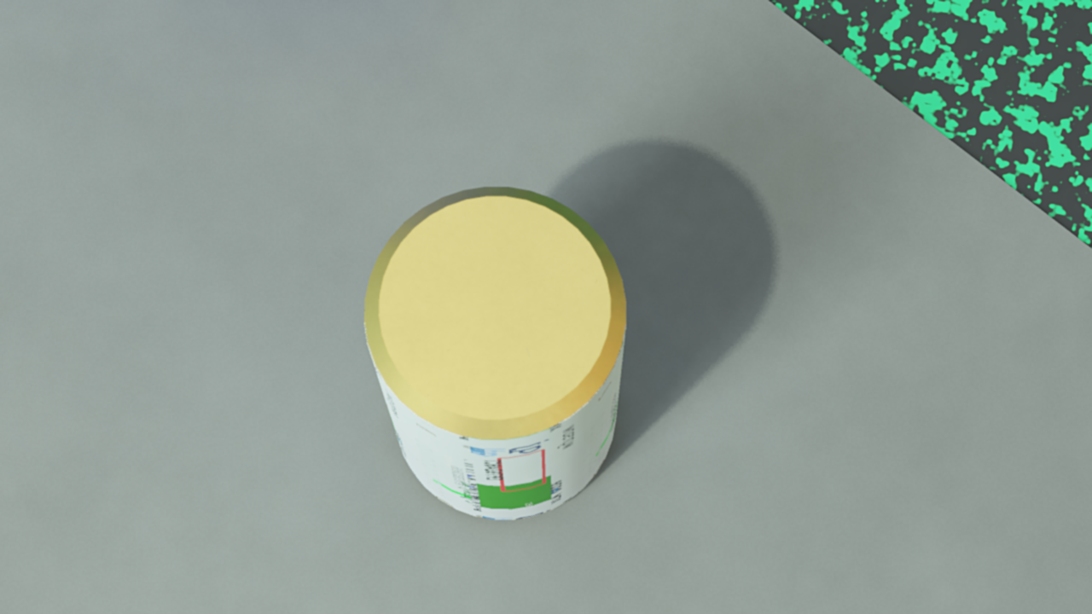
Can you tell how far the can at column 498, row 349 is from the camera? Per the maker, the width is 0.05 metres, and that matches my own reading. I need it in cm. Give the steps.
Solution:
Actual span ≈ 5.0 cm (your figure)
Edges: (370, 353), (622, 353)
Span in pixels = 622 − 370 = 252 px
Focal length ≈ 2330 px
Distance = focal length × actual span / span in pixels = 2330 × 5.0 / 252 = 46.2 cm
